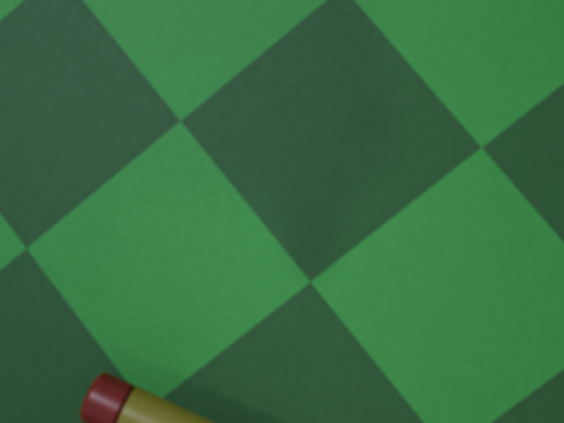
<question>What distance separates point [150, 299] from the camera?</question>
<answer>Roughly 177mm</answer>
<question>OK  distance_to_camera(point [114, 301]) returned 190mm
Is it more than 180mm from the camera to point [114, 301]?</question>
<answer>Yes</answer>
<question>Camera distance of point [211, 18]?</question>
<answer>Roughly 194mm</answer>
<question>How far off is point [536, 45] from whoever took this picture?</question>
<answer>Roughly 191mm</answer>
